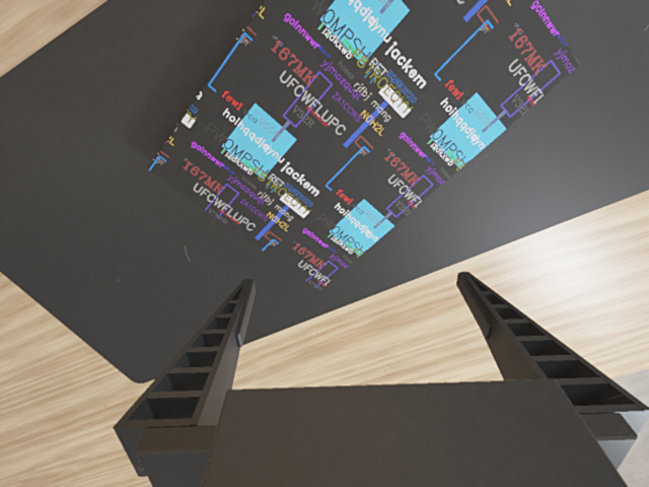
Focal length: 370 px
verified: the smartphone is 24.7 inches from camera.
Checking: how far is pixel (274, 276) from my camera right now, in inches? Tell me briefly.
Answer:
Maybe 11.3 inches.
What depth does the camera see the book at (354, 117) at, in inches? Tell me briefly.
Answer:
The depth is 8.2 inches.
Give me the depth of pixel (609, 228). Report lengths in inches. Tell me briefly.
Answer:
Estimated at 10.5 inches.
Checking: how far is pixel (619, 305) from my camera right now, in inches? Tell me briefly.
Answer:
Close to 12.1 inches.
